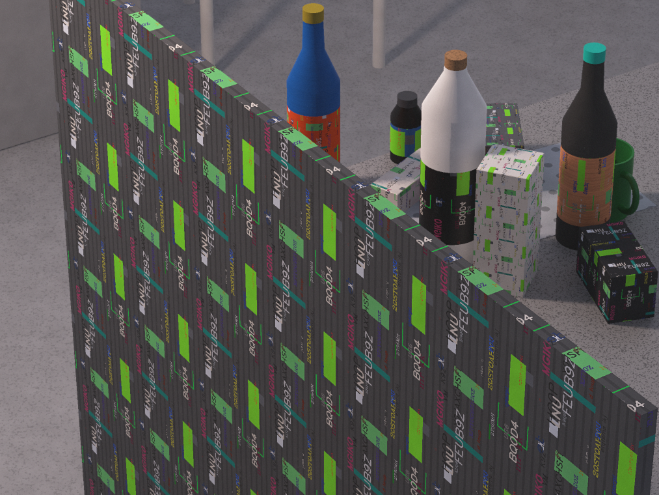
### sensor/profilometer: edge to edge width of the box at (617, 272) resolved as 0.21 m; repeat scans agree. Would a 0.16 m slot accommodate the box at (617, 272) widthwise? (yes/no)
No.

